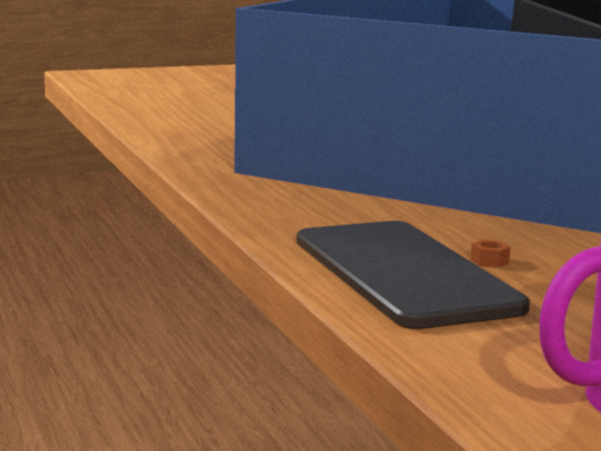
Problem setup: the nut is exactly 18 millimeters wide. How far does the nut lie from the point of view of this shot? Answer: approximately 569 millimeters
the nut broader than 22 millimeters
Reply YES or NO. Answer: NO
